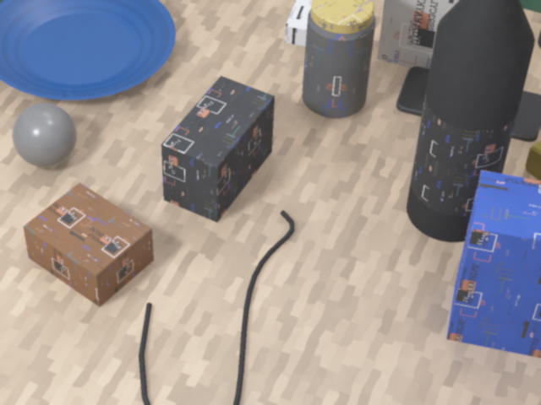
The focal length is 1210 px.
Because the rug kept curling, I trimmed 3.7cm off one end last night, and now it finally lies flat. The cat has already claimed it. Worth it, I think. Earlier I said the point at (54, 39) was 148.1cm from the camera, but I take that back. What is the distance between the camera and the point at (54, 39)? It's 141.1cm away.
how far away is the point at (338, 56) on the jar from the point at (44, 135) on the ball Straight line: 31.6cm.
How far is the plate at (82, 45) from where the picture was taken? Its depth is about 140.5cm.
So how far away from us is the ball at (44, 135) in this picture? Estimated at 122.5cm.
